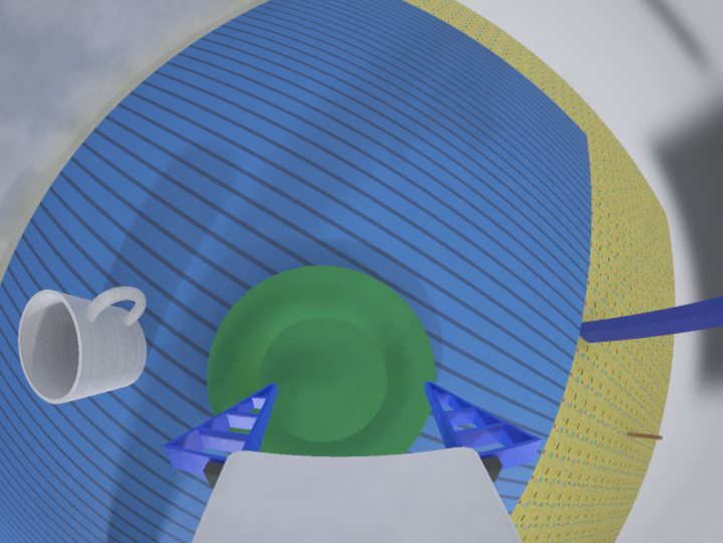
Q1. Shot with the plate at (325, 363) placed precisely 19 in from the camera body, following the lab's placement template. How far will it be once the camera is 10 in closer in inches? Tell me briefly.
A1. Going by the figure you gave, it's 9 in.

